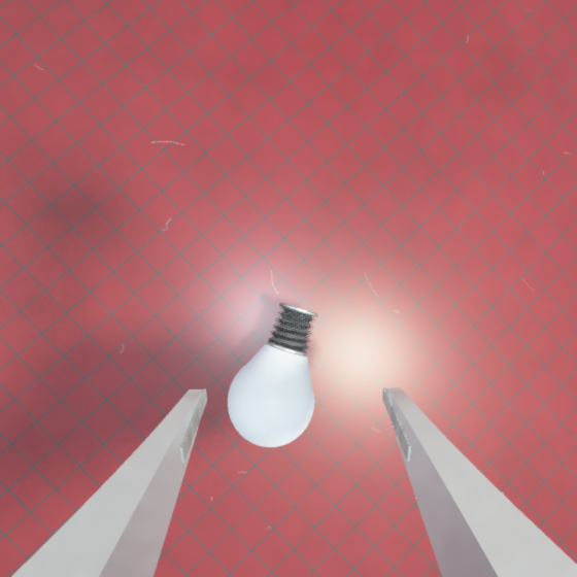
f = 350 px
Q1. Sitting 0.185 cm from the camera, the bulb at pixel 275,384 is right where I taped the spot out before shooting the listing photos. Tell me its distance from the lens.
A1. About 0.185m, going by the photo. Is 0.185 cm a typo?

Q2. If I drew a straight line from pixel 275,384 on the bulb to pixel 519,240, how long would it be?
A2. ~0.207m

